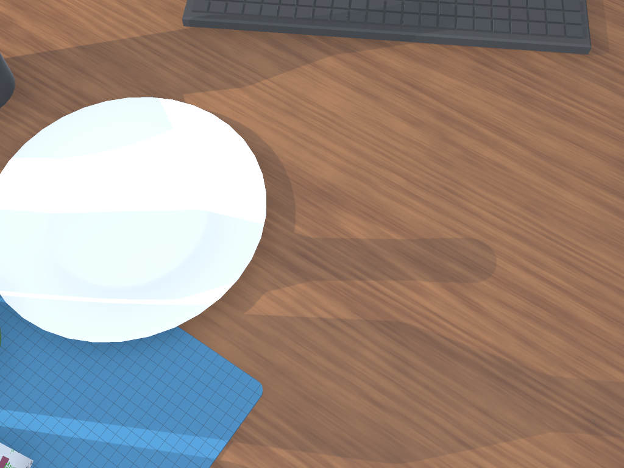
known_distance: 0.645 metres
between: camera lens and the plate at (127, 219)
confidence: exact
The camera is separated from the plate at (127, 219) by 0.645 metres.
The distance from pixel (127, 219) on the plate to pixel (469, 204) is 0.317 metres.
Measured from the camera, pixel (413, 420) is 0.559 metres away.
